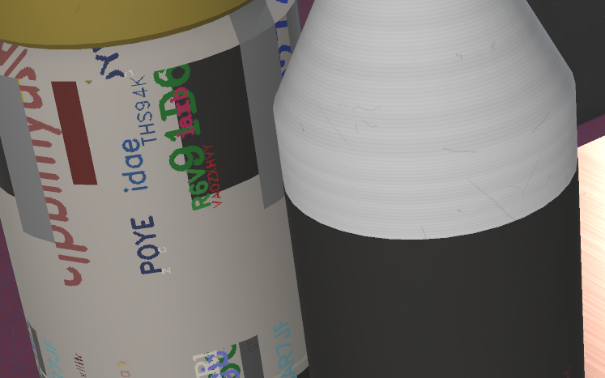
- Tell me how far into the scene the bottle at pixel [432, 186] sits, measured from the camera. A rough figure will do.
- 0.26 m or so.
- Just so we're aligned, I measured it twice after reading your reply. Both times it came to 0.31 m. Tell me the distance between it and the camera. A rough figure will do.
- The depth is 0.31 m.
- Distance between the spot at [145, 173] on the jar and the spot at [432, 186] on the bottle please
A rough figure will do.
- I get 0.09 m.
